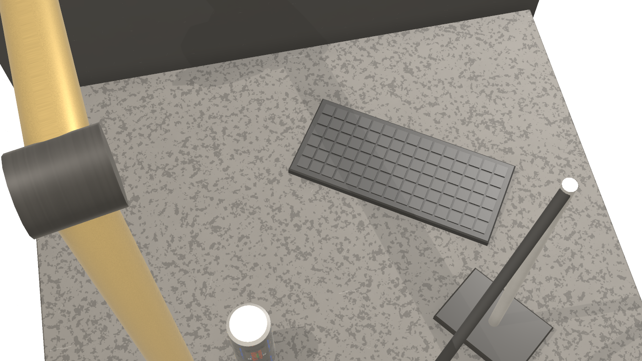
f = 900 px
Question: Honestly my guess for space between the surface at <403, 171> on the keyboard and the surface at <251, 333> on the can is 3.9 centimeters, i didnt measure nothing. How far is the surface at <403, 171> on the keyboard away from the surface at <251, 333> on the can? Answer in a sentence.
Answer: Taking depth into account, the surface at <403, 171> on the keyboard and the surface at <251, 333> on the can are 36 centimeters apart.

